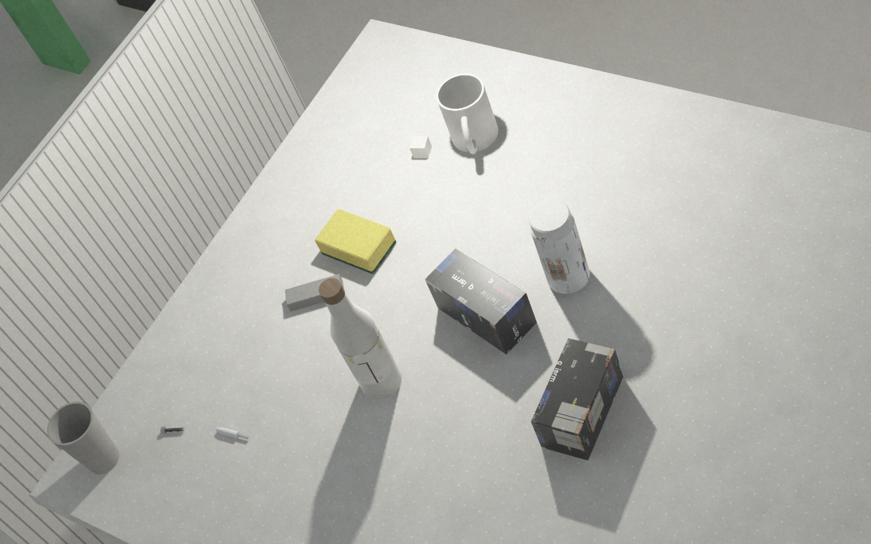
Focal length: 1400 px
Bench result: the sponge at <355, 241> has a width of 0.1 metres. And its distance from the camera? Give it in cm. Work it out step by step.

Actual size = 10.0 cm (given)
Edges: (346, 263), (364, 218)
Apparent size = sqrt((364 - 346)^2 + (263 - 218)^2) = 48 px
Distance from the camera = focal length * actual size / apparent size = 1400 * 10.0 / 48 = 291.7 cm
